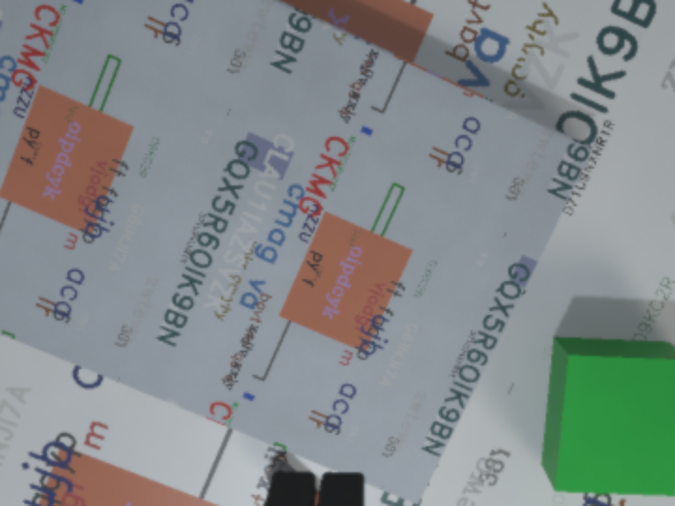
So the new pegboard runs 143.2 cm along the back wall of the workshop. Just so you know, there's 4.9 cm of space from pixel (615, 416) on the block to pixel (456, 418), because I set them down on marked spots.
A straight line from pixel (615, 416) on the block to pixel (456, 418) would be 4.9 cm long.
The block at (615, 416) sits 26.6 cm from the camera.
